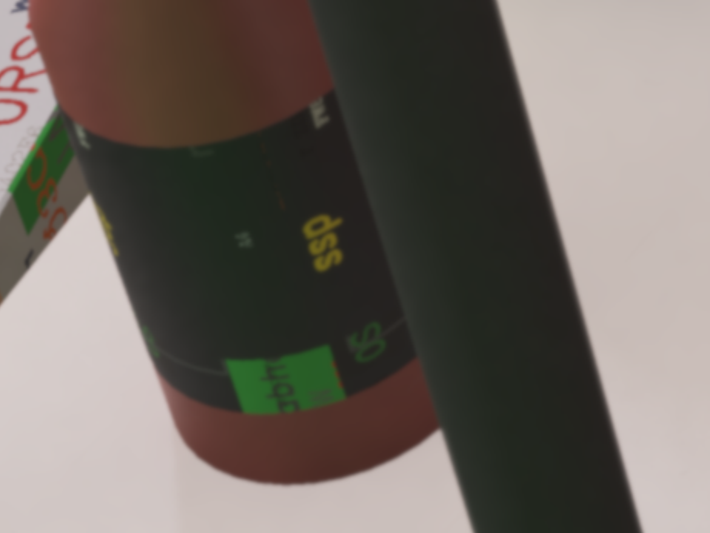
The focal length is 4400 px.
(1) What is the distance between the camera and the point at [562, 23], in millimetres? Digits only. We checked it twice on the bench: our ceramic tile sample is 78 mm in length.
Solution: 719
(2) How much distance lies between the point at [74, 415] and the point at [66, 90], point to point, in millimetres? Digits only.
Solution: 77
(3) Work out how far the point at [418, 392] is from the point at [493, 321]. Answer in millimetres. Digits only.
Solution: 138
